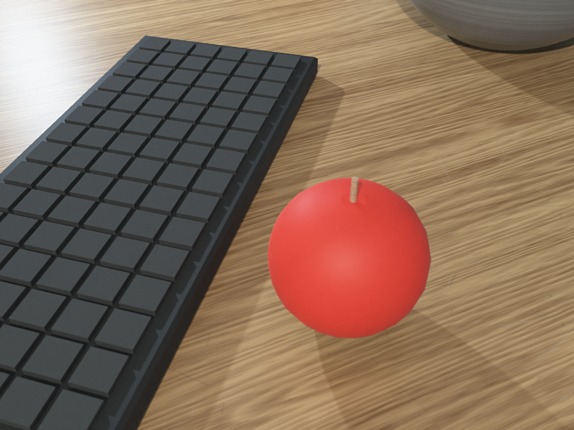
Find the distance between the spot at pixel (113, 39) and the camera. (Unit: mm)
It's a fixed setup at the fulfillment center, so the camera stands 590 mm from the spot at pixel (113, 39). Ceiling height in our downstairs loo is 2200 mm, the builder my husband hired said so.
590 mm
